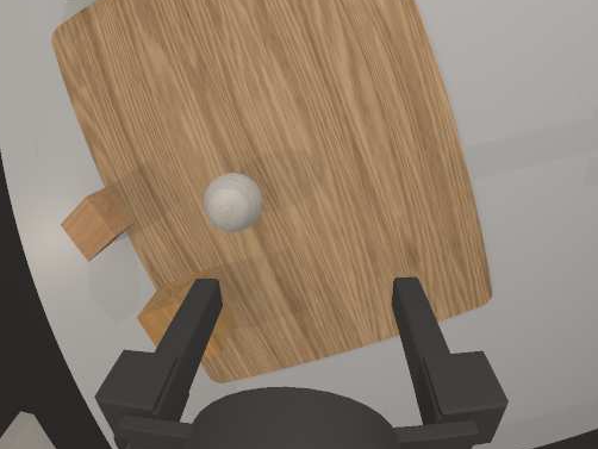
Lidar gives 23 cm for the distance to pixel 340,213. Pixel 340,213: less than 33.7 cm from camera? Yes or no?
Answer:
yes
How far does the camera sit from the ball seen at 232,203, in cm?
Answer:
19.7
